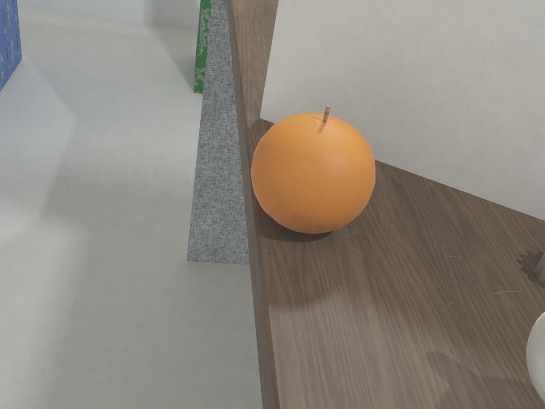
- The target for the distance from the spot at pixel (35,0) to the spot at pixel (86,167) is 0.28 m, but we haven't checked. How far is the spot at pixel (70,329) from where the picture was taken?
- 1.178 m.
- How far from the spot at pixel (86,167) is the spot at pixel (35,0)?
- 1.325 m.
